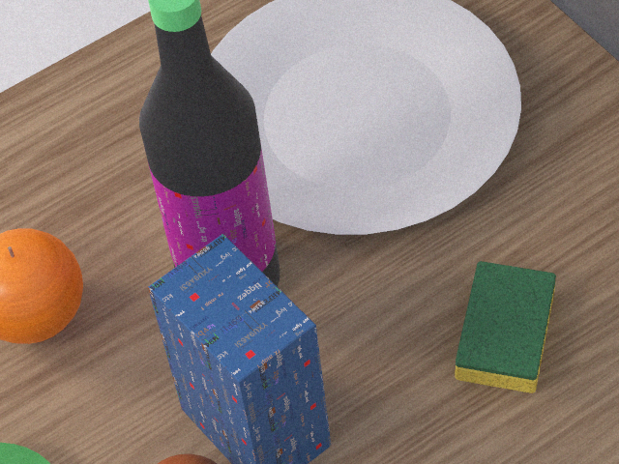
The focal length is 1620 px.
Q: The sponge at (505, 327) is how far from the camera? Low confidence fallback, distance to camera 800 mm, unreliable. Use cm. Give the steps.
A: Actual size ≈ 5.7 cm
Edge pixels: (465, 318), (546, 334)
Size in pixels = √((546 − 465)² + (334 − 318)²) = 83 px
Depth = focal length × actual size / size in pixels = 1620 × 5.7 / 83 = 111.3 cm
